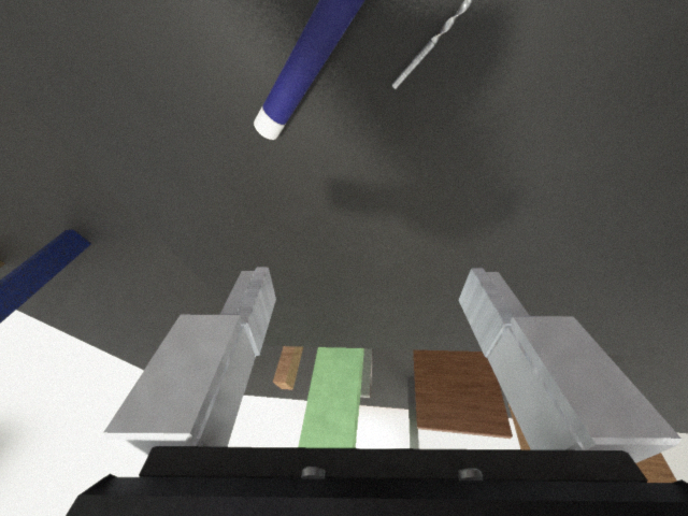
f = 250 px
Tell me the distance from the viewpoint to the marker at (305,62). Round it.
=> about 0.15 m
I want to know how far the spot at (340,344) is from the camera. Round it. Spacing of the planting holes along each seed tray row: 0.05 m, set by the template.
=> about 0.47 m
